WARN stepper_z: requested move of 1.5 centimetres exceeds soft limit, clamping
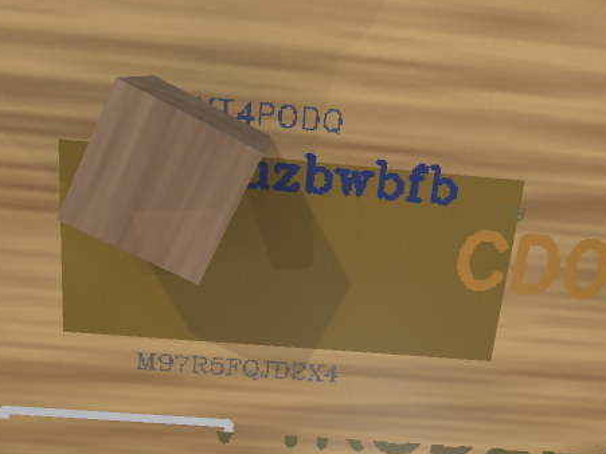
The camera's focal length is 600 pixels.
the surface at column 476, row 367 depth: 16.1 centimetres.
